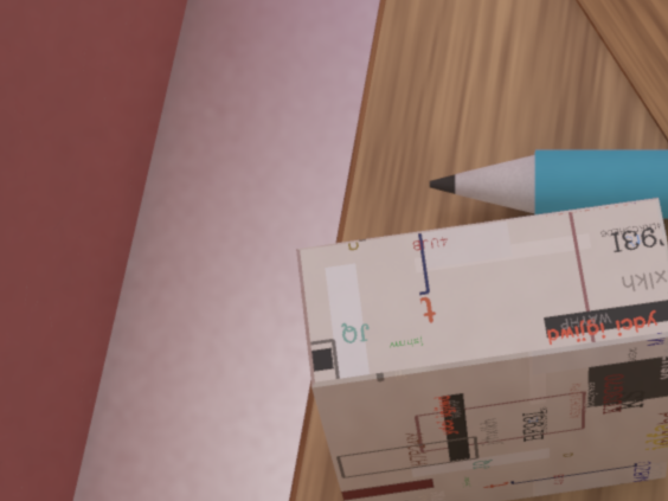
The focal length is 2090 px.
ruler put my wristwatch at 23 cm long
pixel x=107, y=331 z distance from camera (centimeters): 120
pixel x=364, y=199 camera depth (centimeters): 52.8
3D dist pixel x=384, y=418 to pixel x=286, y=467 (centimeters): 73.6
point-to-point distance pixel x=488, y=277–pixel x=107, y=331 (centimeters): 79.7
